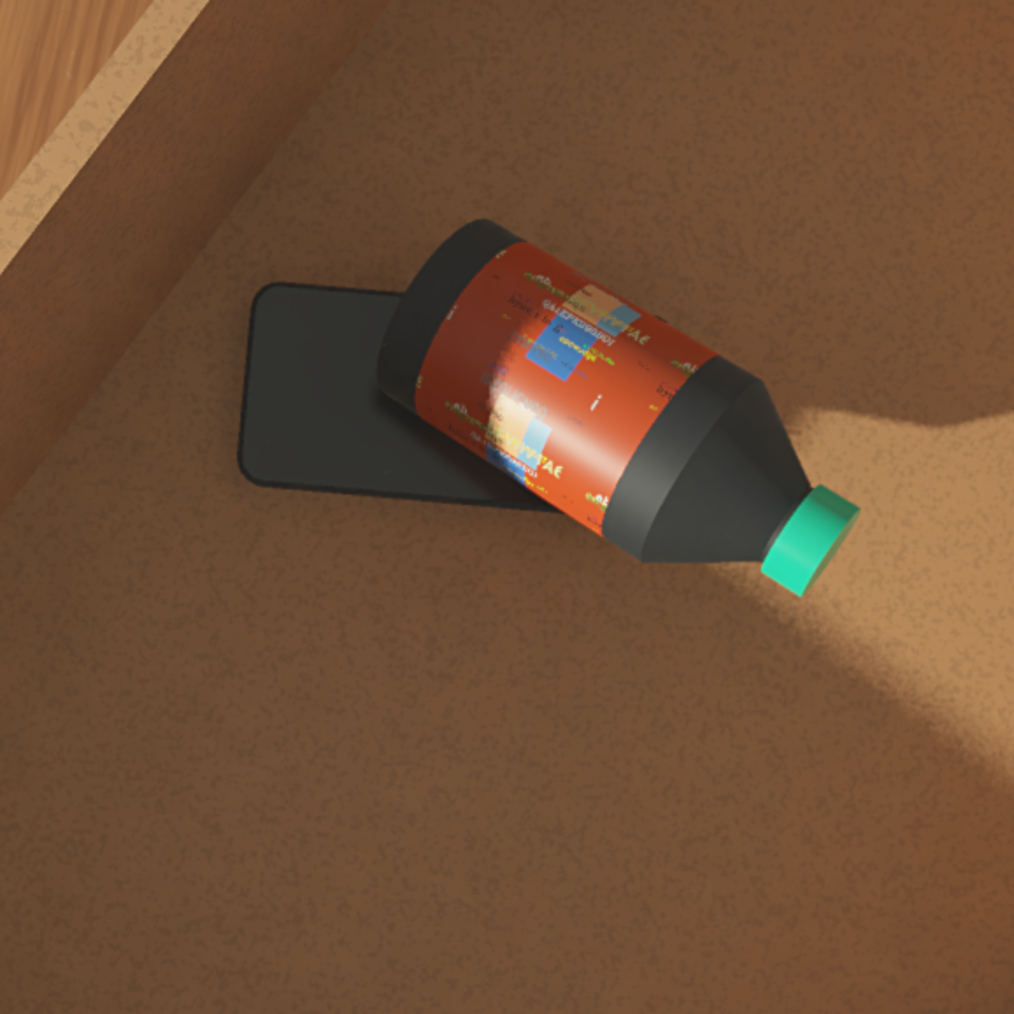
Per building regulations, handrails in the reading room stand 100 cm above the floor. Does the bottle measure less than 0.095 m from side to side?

yes

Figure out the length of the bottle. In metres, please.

around 0.141 m

